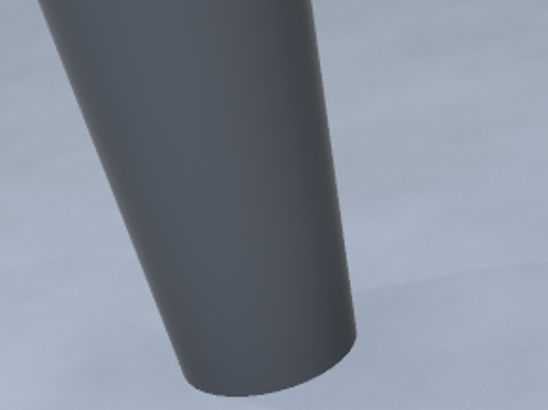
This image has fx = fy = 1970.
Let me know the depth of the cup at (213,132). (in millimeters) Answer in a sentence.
Along the camera's viewing axis, the cup at (213,132) is 456 millimeters out.
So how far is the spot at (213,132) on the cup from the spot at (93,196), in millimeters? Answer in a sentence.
Going straight from the spot at (213,132) on the cup to the spot at (93,196) covers 184 millimeters.
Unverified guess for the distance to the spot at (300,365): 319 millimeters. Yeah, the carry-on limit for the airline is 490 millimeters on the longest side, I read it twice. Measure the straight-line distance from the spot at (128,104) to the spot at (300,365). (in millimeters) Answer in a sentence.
The direct distance between the spot at (128,104) and the spot at (300,365) works out to 82 millimeters.
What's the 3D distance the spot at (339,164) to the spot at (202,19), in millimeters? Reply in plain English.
Straight-line distance, the spot at (339,164) to the spot at (202,19): 176 millimeters.
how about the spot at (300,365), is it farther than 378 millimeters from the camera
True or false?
True.
